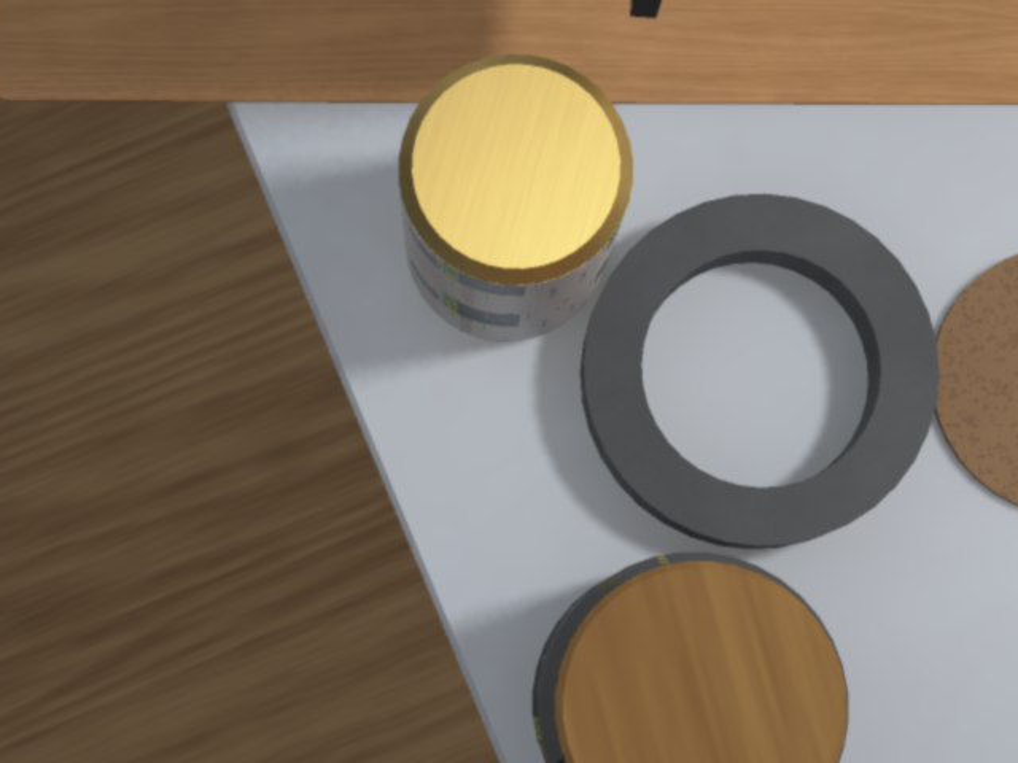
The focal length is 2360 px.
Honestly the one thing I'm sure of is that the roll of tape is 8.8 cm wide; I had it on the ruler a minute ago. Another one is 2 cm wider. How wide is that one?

10.8 cm.

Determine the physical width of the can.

5 cm.

